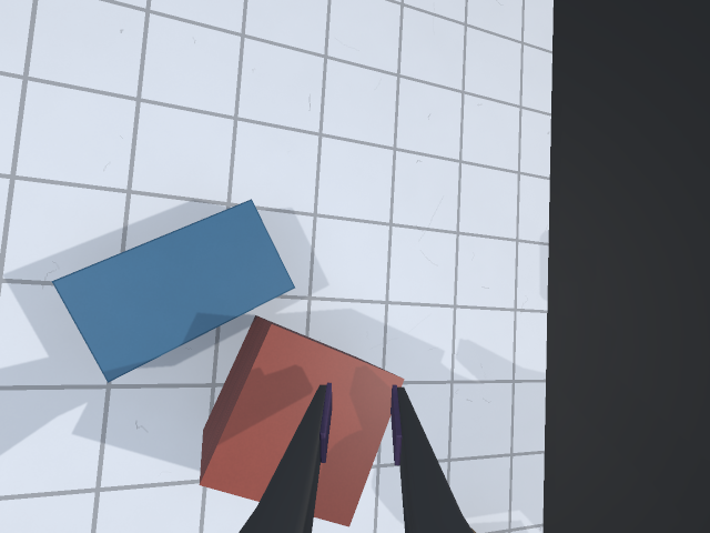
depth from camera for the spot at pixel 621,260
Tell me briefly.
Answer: Approximately 116.5 cm.
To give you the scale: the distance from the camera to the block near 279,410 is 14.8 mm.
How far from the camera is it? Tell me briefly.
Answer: I think there's been a mix-up: it looks like 14.8 cm, not 14.8 mm.
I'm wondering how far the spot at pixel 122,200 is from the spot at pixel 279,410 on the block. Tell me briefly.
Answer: Looks like 12.2 cm.
